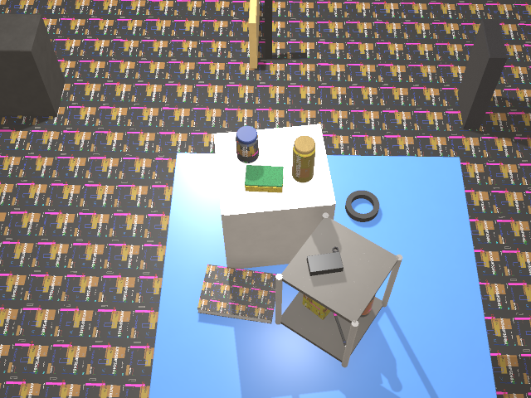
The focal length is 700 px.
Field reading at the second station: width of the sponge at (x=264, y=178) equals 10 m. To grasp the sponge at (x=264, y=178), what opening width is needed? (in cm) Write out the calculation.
10 m can't be right, so I'll go by the picture.
Depth ≈ 200.2 cm
Endpoints: (246, 178), (282, 179)
Size in the image = √((282 − 246)² + (179 − 178)²) = 36 px
Real size = depth × size in the image / focal length = 200.2 × 36 / 700 = 10.3 cm
